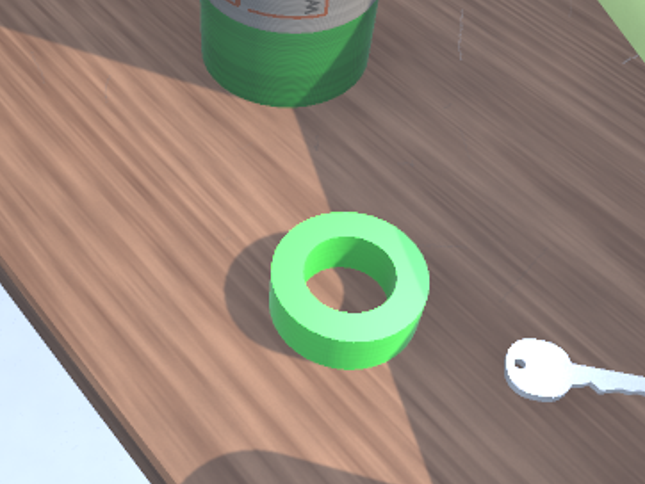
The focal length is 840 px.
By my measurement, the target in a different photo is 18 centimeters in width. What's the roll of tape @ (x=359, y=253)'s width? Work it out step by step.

Distance: about 28.5 cm
Edges: (271, 278), (424, 303)
Span in pixels = sqrt((424 - 271)^2 + (303 - 278)^2) = 155 px
Real span = distance * span in pixels / focal length = 28.5 * 155 / 840 = 5.3 cm
